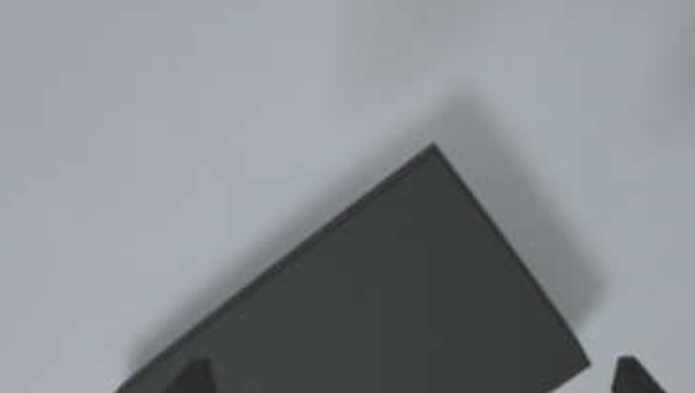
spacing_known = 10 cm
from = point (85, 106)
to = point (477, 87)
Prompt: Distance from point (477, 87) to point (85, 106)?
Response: 10 cm

